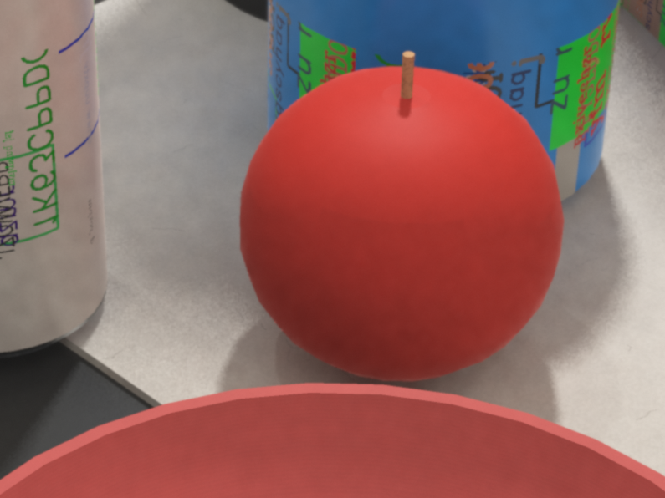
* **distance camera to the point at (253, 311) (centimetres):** 48.7
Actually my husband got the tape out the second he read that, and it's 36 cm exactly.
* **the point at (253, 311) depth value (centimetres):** 36
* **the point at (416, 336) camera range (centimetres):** 32.1
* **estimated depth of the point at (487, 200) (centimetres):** 31.8
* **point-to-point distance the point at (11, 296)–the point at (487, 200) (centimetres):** 8
